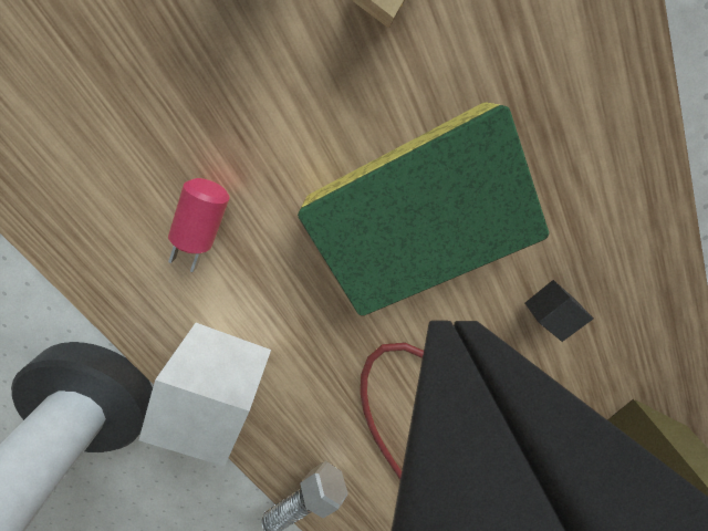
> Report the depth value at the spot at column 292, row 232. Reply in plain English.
About 0.217 m.
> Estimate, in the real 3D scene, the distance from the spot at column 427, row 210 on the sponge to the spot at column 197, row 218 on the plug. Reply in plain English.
The distance is about 0.115 m.
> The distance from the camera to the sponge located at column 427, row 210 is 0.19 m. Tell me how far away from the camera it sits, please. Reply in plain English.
The camera is 0.19 m from the sponge located at column 427, row 210.
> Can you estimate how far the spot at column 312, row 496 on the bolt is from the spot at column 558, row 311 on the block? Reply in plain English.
Straight line: 0.238 m.
